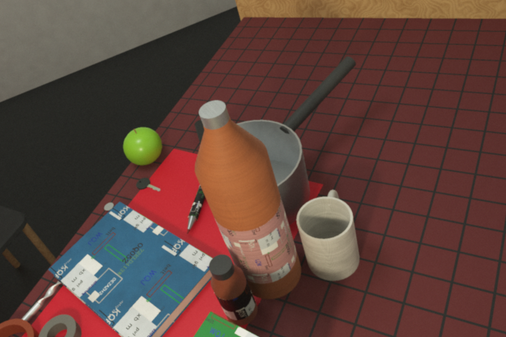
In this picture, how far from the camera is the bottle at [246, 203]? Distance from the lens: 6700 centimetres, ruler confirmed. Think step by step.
6700 centimetres can't be right, so I'll go by the picture.
Actual size ~ 8.3 cm
Opposite edges: (212, 213), (277, 185)
Size in the image = sqrt((277 - 212)**2 + (213 - 185)**2) = 71 px
Focal length ~ 510 px
Distance = focal length * actual size / size in the image = 510 * 8.3 / 71 = 59.6 cm
